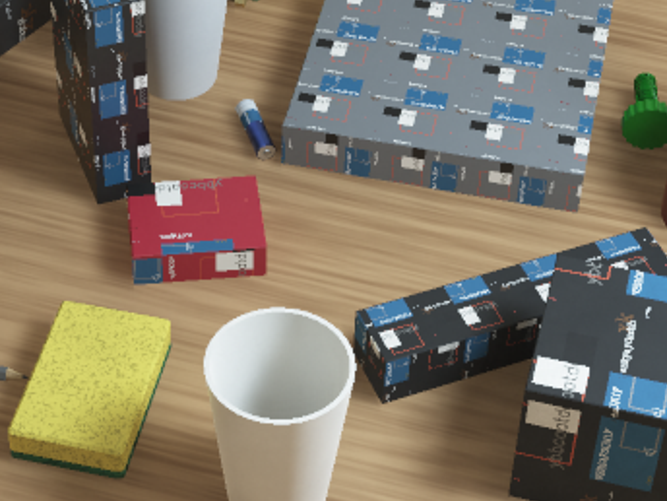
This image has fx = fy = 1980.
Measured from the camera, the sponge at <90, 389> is 120 cm away.
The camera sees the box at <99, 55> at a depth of 126 cm.
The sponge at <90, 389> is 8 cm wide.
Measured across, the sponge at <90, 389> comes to 8 cm.
